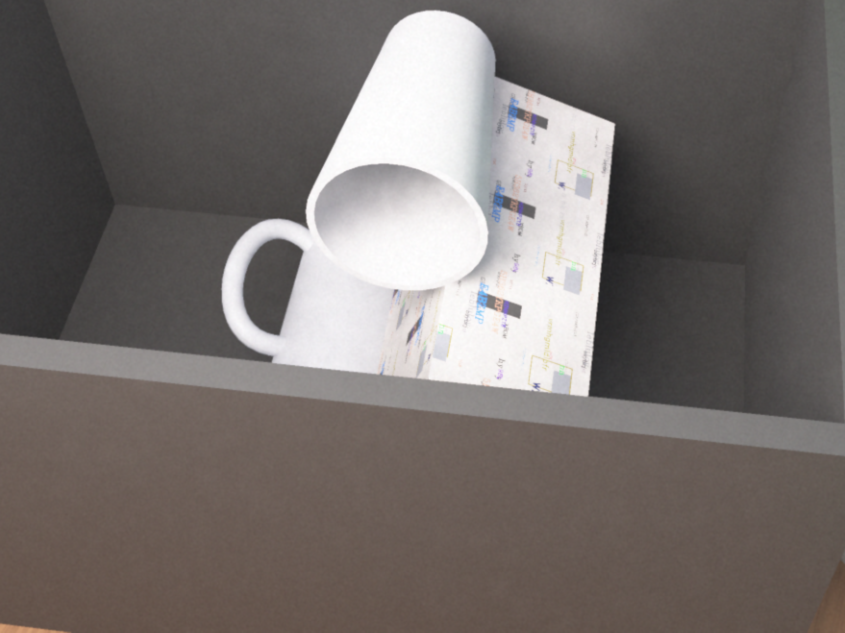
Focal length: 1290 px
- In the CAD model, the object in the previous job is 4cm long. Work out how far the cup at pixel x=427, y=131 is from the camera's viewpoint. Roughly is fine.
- 49cm.
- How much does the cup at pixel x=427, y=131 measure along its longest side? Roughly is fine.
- Maybe 12cm.
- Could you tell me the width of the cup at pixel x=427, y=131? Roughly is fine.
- It's about 6cm across.
